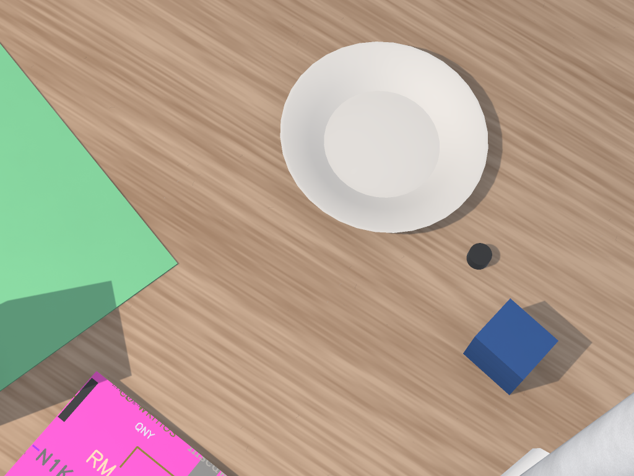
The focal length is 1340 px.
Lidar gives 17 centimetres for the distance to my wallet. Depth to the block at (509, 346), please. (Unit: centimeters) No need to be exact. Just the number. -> 102
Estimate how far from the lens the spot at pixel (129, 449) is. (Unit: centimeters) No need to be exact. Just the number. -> 100
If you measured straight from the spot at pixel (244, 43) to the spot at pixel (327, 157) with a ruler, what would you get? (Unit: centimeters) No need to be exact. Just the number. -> 13
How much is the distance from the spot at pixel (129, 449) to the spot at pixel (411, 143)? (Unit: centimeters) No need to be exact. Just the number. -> 35
